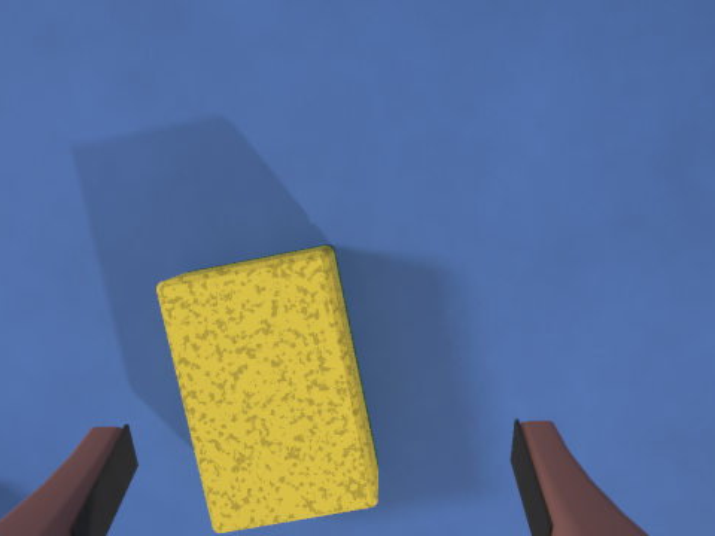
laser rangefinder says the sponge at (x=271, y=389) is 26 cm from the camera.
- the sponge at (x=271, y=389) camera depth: 26 cm
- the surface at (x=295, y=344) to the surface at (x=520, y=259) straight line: 11 cm
